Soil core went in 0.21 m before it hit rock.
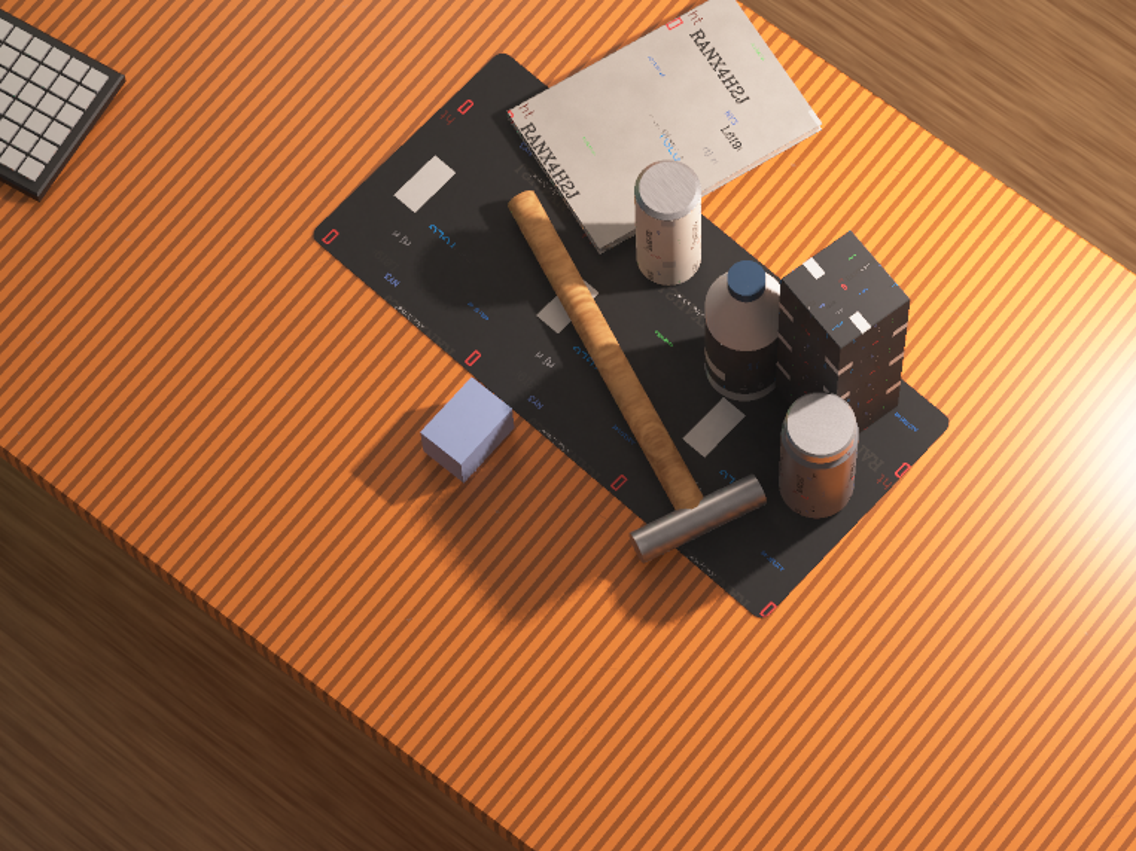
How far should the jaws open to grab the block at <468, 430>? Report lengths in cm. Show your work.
Depth ≈ 324.8 cm
Opposite edges: (438, 461), (497, 397)
Size in pixels = √((497 - 438)² + (461 - 397)²) = 87 px
Focal length ≈ 4070 px
Real size = depth × size in pixels / focal length = 324.8 × 87 / 4070 = 6.9 cm
